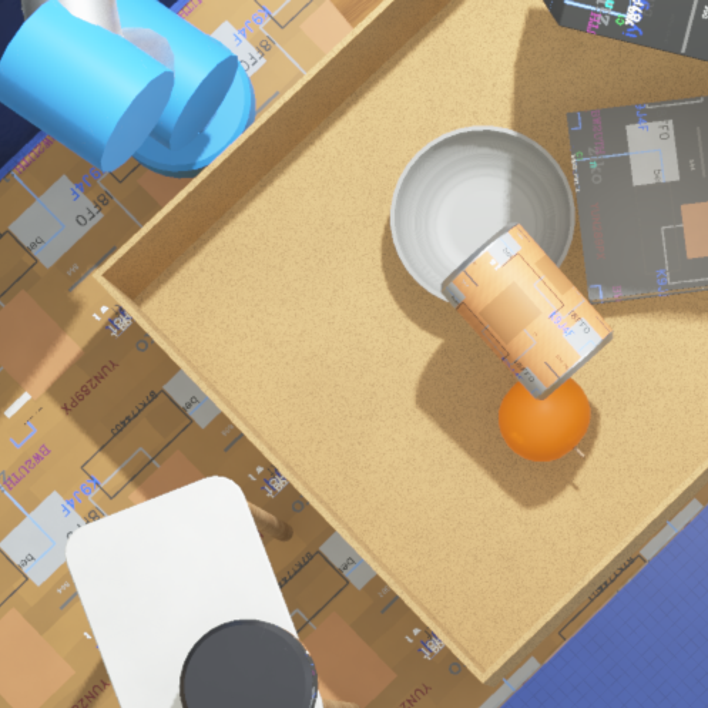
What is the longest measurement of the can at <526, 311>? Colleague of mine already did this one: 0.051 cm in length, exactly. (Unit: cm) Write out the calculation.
0.051 cm can't be right, so I'll go by the picture.
Distance from the camera: about 206.7 cm
Endpoints: (475, 252), (578, 369)
Apparent span = sqrt((578 - 475)^2 + (369 - 252)^2) = 156 px
Focal length: about 2960 px
Real span = distance from the camera * apparent span / focal length = 206.7 * 156 / 2960 = 10.9 cm
